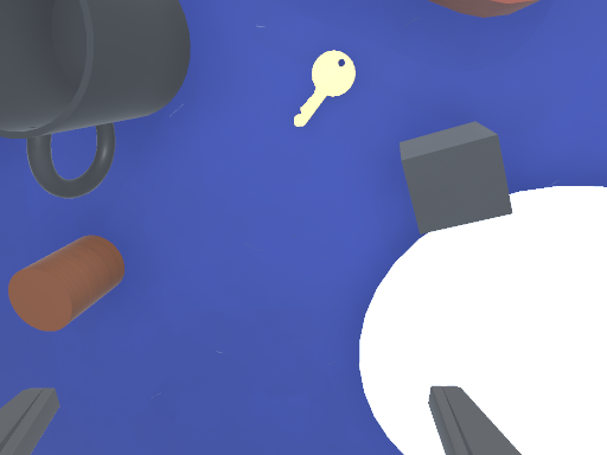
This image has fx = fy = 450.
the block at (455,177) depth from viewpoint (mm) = 201
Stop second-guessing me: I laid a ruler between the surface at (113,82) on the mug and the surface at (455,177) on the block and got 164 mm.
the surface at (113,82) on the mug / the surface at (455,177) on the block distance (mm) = 164
